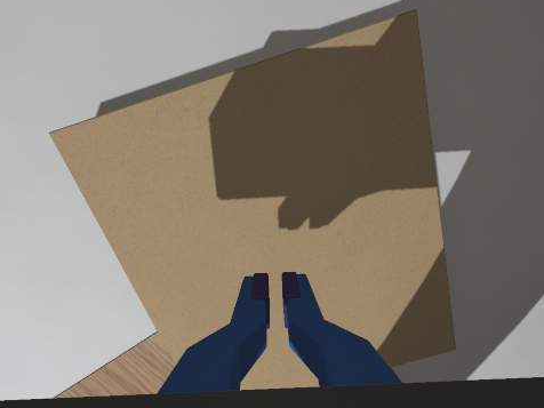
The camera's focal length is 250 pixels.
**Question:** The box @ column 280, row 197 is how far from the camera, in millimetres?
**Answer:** The depth is 136 mm.

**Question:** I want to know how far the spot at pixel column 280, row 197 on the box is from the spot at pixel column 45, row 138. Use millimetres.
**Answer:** approx 150 mm

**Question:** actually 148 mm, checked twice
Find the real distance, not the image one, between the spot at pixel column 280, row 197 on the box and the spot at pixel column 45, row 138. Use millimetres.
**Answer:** It's 148 mm.

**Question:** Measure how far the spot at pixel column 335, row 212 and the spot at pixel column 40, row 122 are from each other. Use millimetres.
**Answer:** Straight line: 182 mm.

